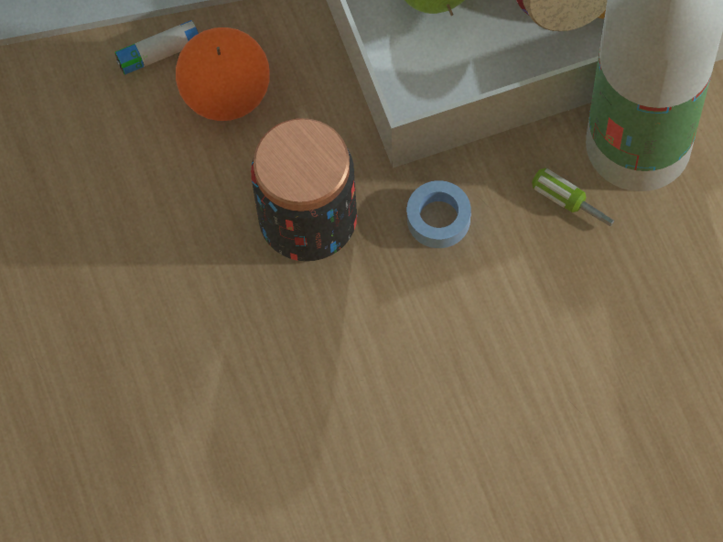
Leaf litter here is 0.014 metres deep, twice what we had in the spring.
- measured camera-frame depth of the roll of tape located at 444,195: 1.81 metres.
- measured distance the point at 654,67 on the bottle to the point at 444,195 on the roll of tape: 0.26 metres.
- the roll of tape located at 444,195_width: 0.05 metres.
